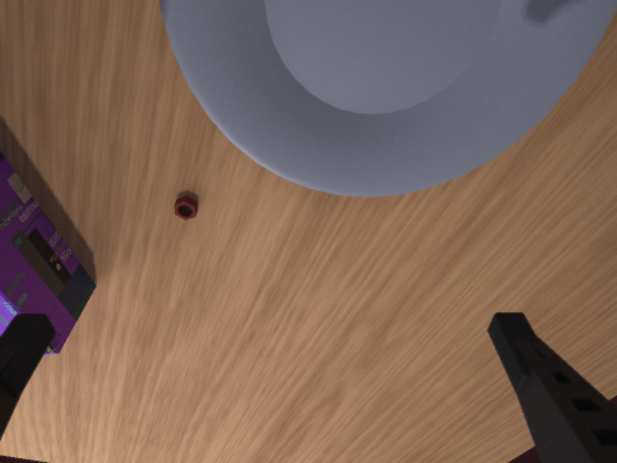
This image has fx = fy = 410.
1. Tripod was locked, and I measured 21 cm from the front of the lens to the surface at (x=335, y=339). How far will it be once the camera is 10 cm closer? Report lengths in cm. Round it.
11 cm
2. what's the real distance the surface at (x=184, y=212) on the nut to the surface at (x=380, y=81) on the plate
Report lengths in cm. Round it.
9 cm
